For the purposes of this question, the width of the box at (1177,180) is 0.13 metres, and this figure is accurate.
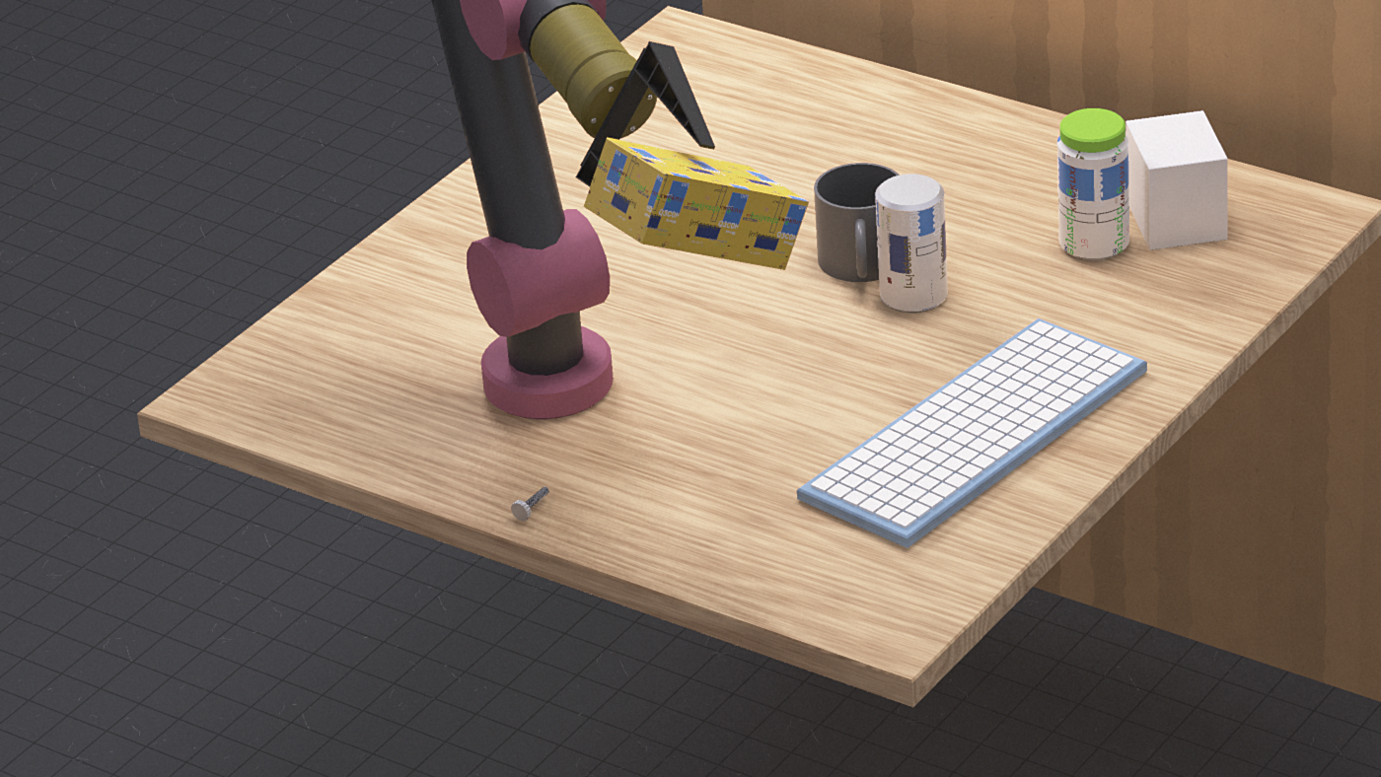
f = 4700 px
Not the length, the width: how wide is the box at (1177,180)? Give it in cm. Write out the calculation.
Real span = 13.0 cm (as stated)
There's nothing to calculate: the width is 13.0 cm.
